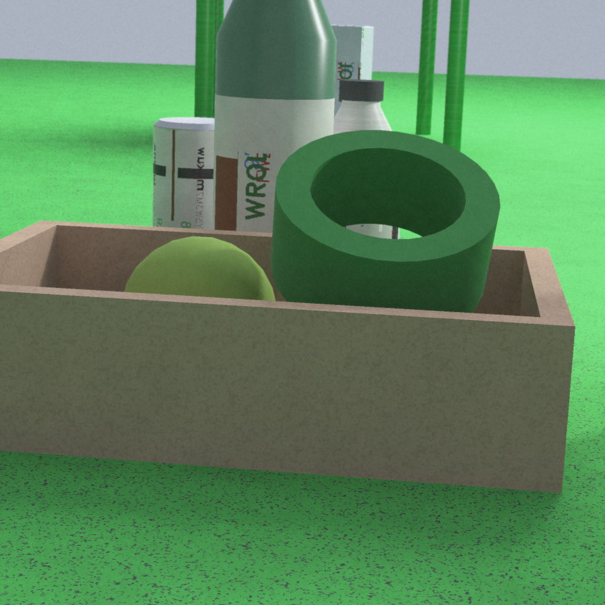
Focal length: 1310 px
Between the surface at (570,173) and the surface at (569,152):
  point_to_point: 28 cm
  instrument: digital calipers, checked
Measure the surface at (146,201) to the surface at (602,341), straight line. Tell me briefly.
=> 59.2 cm
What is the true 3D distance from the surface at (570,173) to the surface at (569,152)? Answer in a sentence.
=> The answer is 28 cm.
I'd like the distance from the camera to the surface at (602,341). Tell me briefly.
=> Depth: 74 cm.
